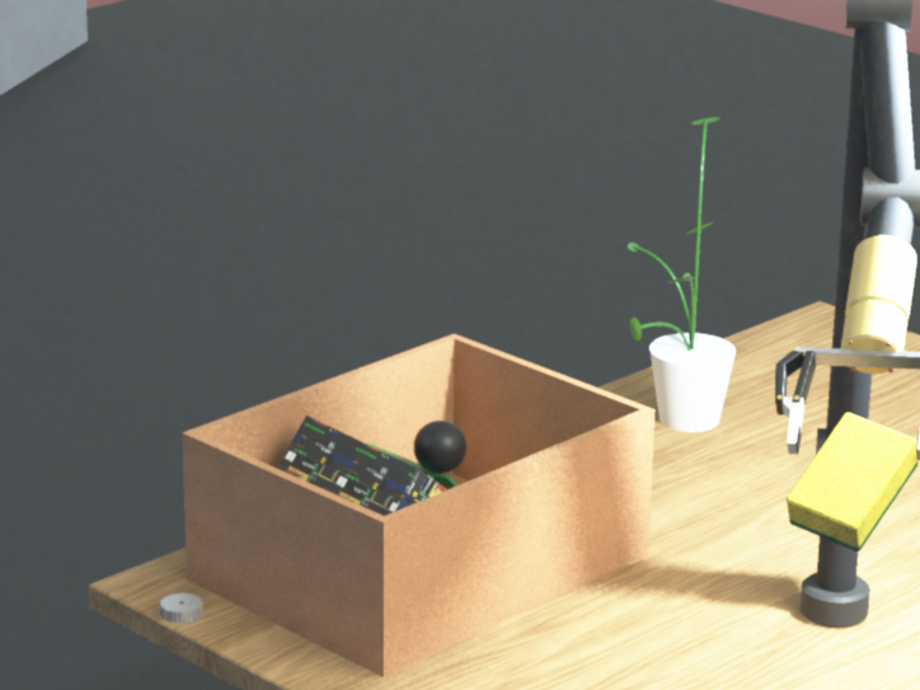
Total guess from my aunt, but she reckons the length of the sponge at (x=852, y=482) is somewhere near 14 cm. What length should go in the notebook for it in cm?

11

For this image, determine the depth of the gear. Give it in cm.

297

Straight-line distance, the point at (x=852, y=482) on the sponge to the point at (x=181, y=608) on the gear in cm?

81

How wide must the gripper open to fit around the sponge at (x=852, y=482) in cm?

8

